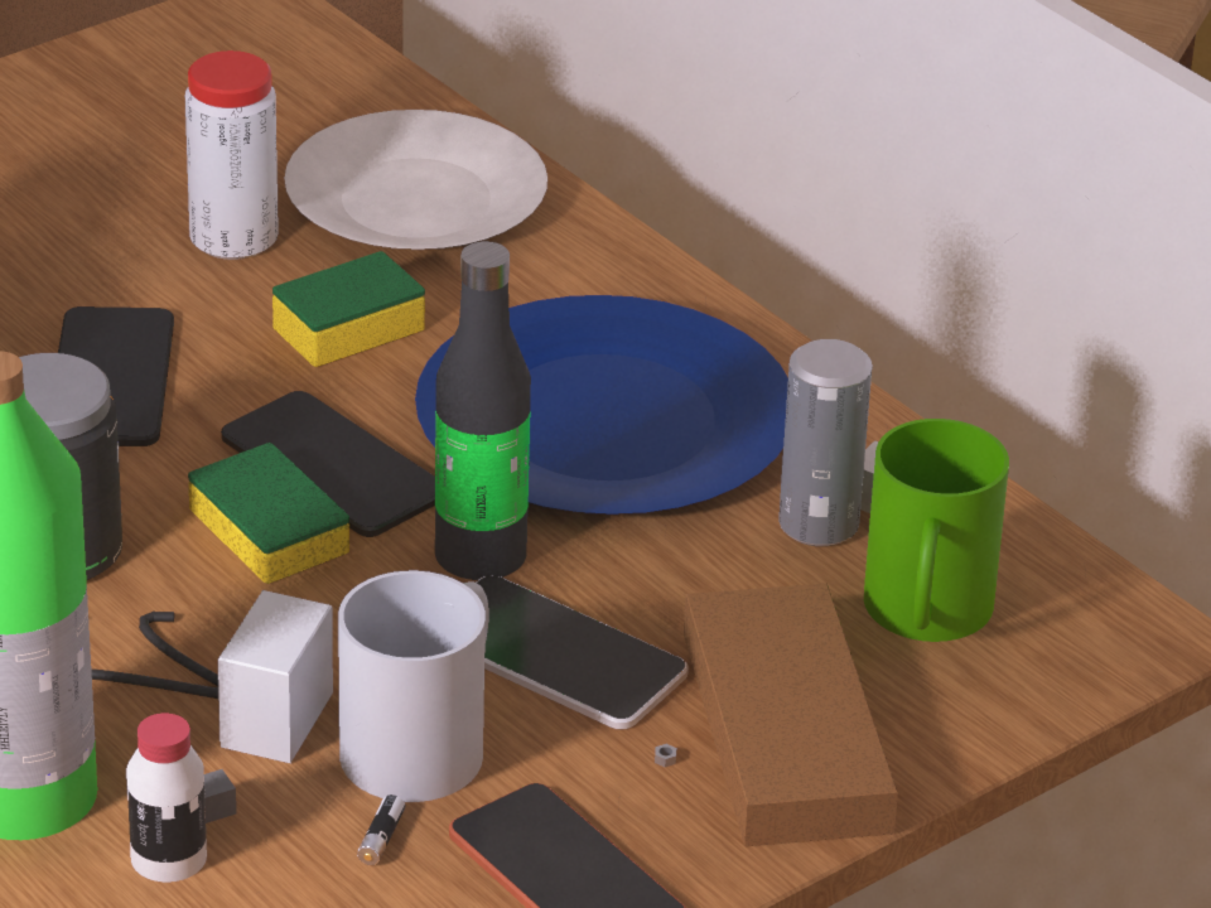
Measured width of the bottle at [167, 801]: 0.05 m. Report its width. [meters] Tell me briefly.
The bottle at [167, 801] measures 0.05 m across.
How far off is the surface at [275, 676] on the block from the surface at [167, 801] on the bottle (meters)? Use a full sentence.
The straight-line distance between the surface at [167, 801] on the bottle and the surface at [275, 676] on the block is 0.14 m.
